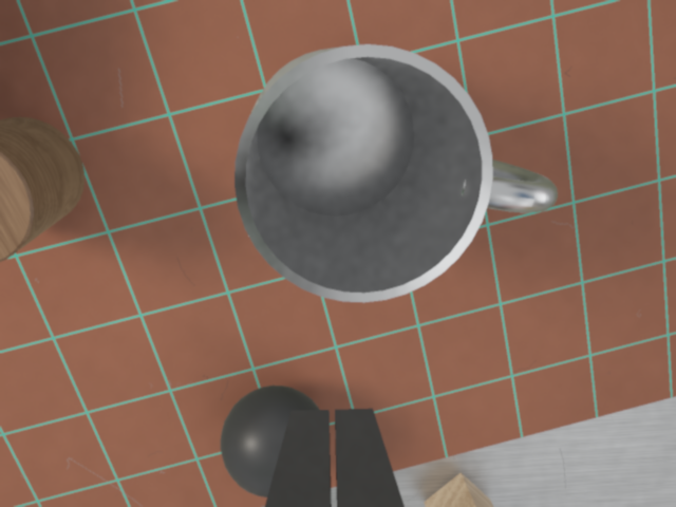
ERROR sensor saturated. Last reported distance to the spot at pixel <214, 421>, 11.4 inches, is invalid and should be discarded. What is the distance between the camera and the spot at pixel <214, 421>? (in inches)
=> Roughly 11.3 inches.
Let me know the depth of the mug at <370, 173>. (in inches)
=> Roughly 9.9 inches.
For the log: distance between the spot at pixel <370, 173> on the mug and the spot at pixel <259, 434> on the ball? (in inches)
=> Roughly 4.7 inches.
